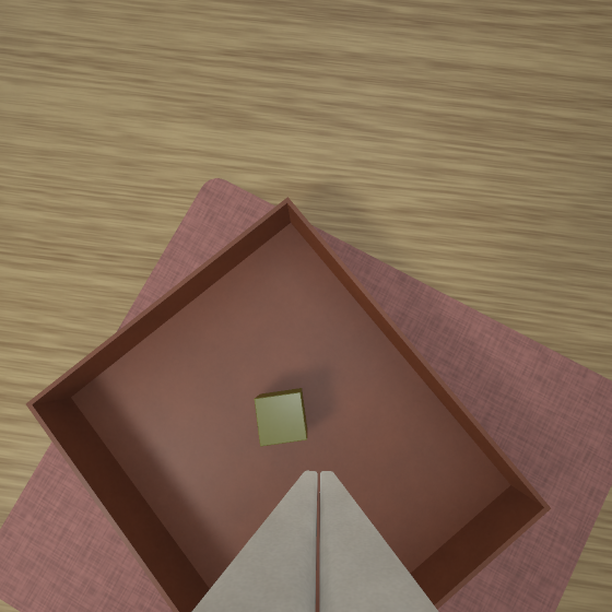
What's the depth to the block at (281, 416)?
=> 25 centimetres
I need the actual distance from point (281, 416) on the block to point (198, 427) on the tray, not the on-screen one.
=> 7 centimetres
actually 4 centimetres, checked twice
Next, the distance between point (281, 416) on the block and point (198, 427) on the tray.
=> 4 centimetres
